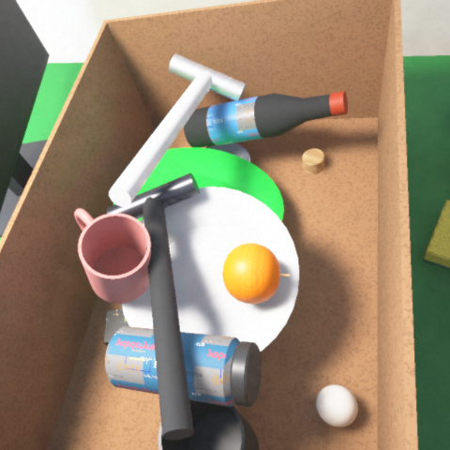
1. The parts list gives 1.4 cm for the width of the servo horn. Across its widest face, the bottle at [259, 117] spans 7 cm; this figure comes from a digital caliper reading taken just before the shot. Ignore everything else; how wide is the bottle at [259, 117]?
7 cm
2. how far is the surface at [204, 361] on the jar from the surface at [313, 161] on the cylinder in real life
approx. 46.1 cm
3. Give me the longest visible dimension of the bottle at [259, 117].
approx. 28.2 cm
